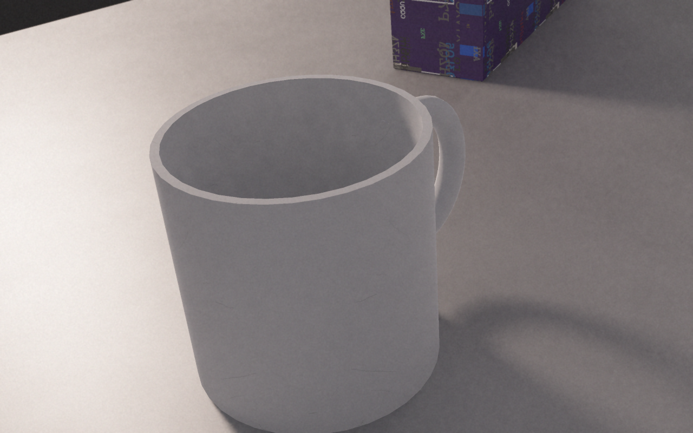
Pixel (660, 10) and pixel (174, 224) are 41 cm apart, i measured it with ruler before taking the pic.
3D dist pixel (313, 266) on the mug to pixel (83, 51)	39.1 cm
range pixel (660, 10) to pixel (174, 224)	41 cm
